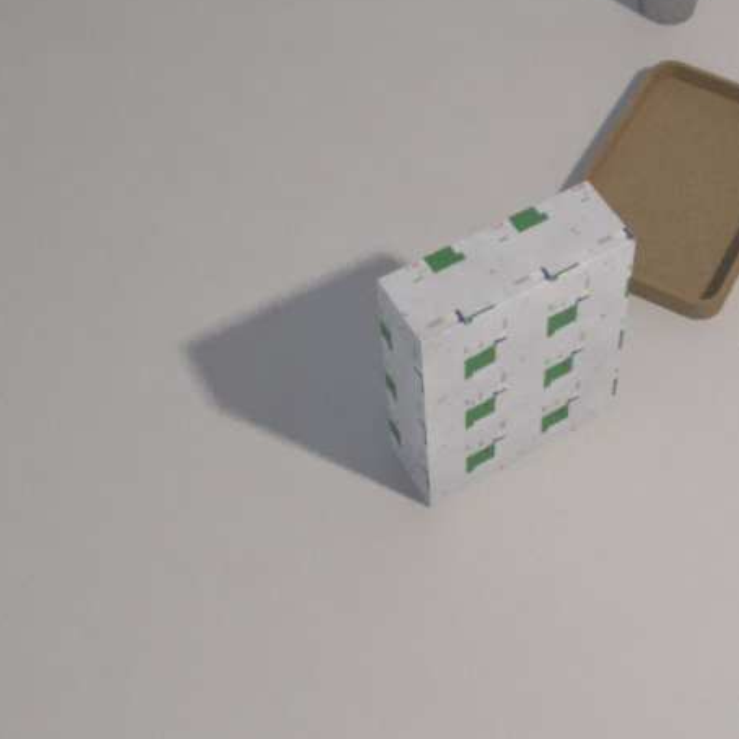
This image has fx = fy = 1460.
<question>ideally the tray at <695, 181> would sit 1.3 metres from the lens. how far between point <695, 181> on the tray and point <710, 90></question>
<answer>0.11 metres</answer>
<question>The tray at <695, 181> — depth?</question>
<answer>1.241 metres</answer>
